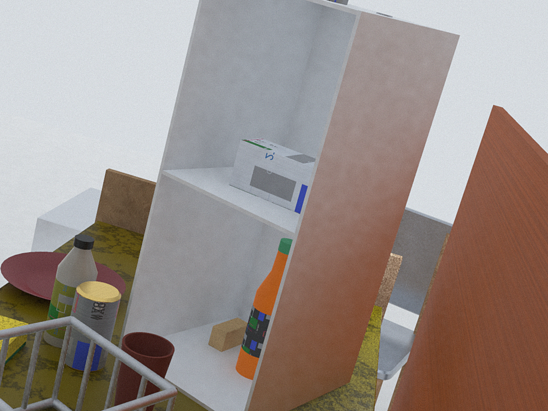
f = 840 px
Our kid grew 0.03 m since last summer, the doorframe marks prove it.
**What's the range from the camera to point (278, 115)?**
Somewhere near 1.439 m.

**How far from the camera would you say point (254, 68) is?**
Point (254, 68) sits about 1.337 m away.

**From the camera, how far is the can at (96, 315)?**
Approximately 1.213 m.

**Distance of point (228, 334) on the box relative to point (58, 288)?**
Around 0.297 m, point to point.

